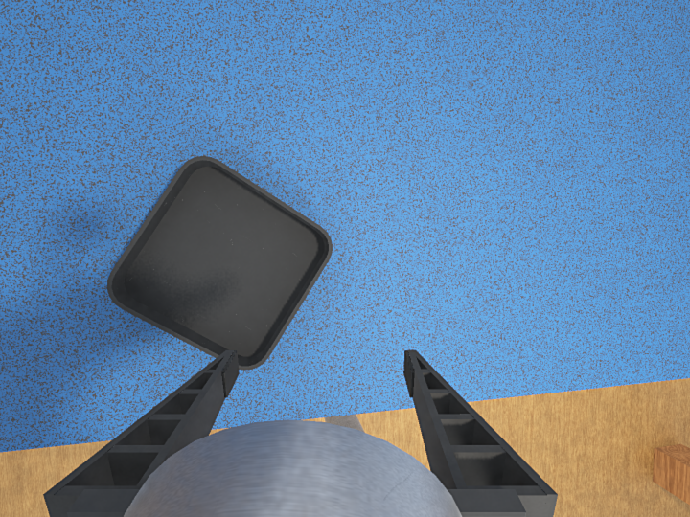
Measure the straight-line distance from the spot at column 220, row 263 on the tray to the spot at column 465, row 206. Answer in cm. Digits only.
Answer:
32.3
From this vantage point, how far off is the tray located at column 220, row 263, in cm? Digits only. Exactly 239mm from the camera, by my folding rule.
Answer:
23.9
